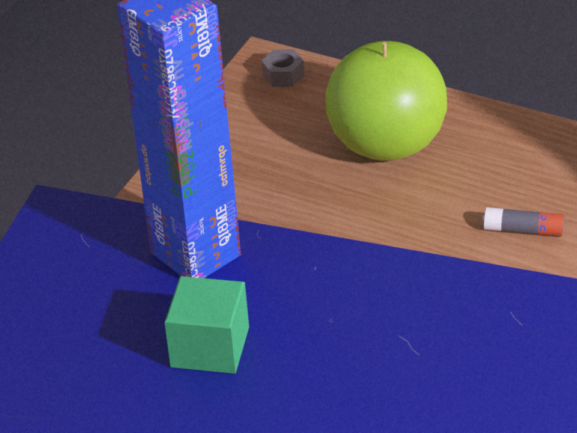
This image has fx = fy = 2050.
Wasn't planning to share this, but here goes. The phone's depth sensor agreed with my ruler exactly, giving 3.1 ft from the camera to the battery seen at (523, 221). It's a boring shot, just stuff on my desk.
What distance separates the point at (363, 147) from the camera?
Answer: The depth is 3.2 ft.
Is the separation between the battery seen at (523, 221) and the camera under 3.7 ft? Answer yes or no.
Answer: yes
